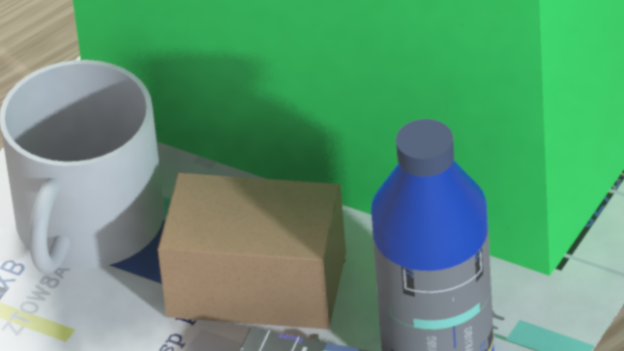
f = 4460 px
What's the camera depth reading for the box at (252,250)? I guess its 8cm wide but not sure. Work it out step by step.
Real span ~ 10.5 cm
Edge pixels: (160, 244), (344, 257)
Span in pixels = sqrt((344 - 160)**2 + (257 - 244)**2) = 184 px
Distance from the camera = focal length * real span / span in pixels = 4460 * 10.5 / 184 = 254.5 cm
